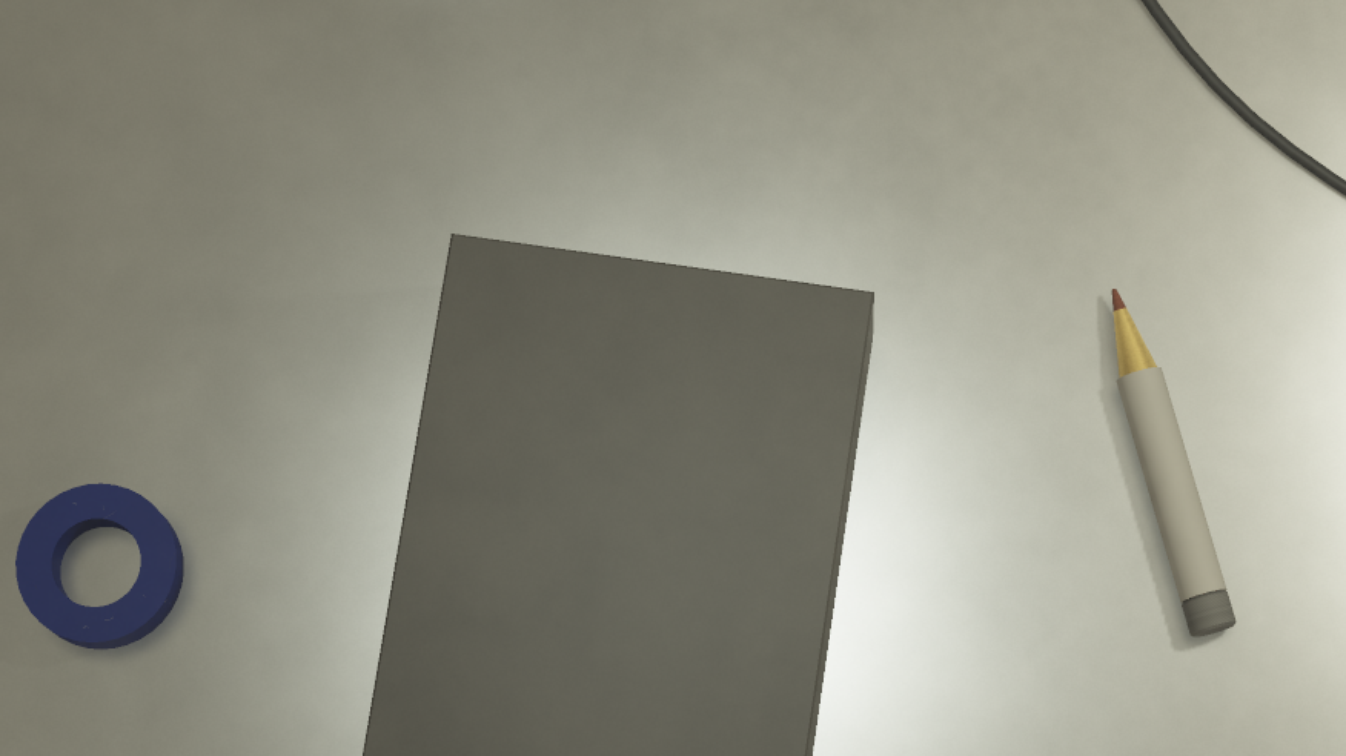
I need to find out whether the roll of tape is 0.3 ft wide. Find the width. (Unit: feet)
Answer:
0.2 ft
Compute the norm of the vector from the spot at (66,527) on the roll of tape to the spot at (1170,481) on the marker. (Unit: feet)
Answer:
1.3 ft
